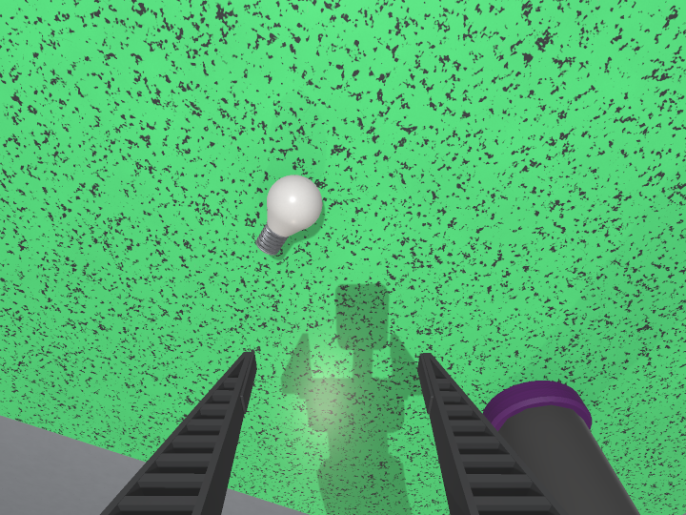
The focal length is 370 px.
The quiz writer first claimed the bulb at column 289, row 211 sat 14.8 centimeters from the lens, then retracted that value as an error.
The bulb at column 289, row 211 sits 21.6 centimeters from the camera.
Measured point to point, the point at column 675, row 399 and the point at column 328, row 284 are 33.2 centimeters apart.
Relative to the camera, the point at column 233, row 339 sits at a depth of 31.3 centimeters.
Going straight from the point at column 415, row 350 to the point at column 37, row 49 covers 32.1 centimeters.
